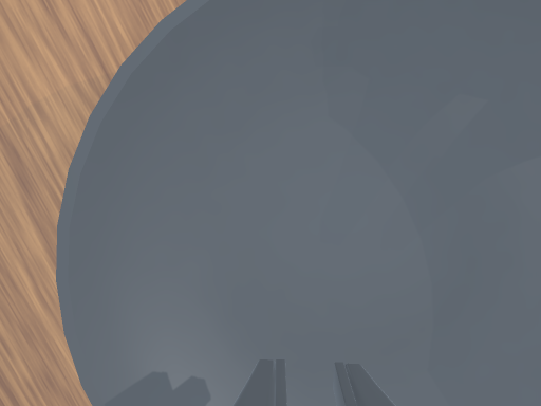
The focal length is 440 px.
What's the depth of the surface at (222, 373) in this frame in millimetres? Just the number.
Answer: 134
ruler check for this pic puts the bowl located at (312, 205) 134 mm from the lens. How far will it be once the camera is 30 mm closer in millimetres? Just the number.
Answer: 104
